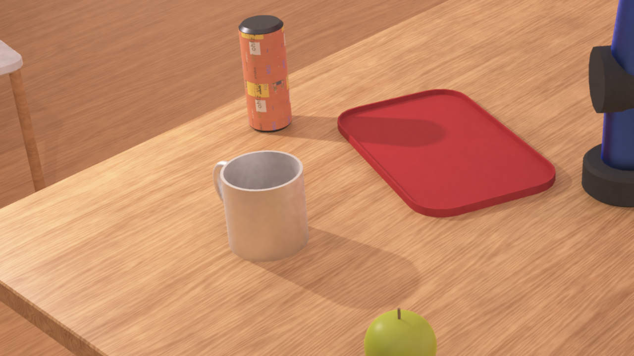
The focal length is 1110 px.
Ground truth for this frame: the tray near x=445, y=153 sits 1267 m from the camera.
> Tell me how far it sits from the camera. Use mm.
About 1267 millimetres, going by the photo. Is 1267 m a typo?
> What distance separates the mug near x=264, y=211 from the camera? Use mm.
approximately 1075 millimetres
